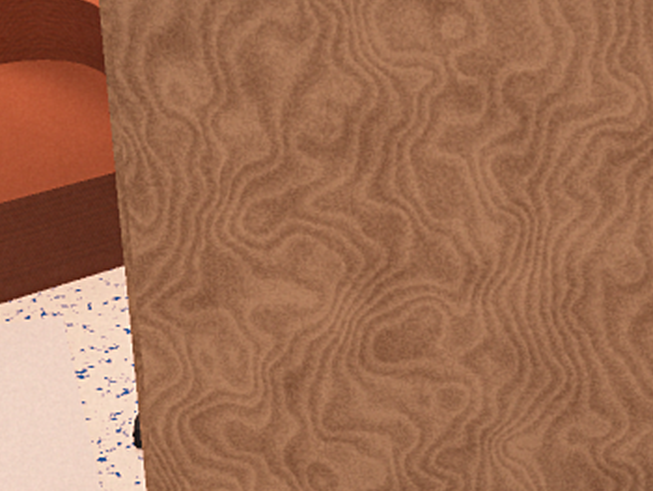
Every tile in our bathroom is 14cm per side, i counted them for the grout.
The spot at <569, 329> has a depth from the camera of 28.7cm.
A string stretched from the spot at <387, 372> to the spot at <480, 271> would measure 3cm.
